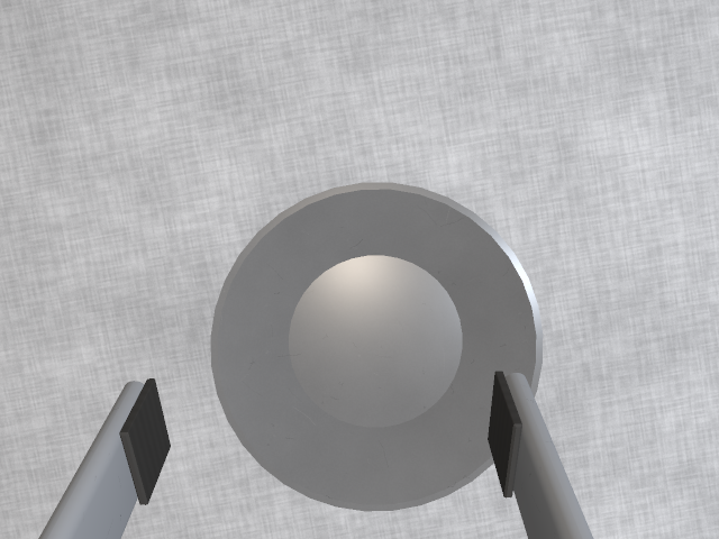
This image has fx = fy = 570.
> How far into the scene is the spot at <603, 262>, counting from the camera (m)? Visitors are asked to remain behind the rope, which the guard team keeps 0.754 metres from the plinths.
0.271 metres
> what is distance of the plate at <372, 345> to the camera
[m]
0.267 metres
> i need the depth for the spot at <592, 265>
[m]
0.271 metres
